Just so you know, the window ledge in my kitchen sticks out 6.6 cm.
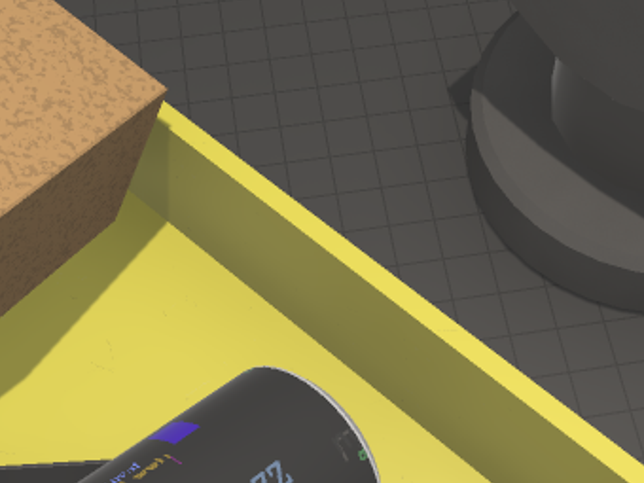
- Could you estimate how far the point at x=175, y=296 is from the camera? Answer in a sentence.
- The point at x=175, y=296 sits about 47.4 cm away.
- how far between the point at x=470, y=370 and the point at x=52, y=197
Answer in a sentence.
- It comes to 13.2 cm.
